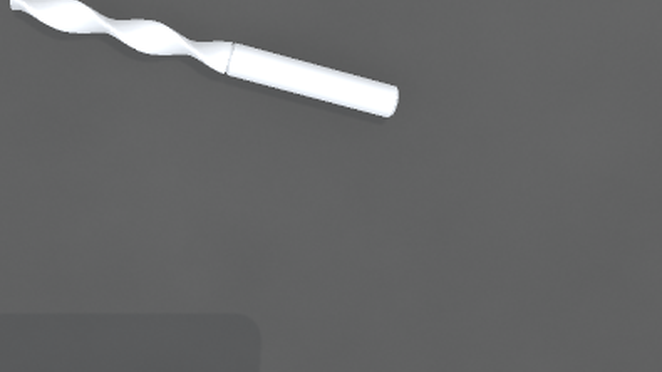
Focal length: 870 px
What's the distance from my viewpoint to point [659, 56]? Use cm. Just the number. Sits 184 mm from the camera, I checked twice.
18.4

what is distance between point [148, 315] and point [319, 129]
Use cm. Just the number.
6.1

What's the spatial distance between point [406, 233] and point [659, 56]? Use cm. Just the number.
6.6

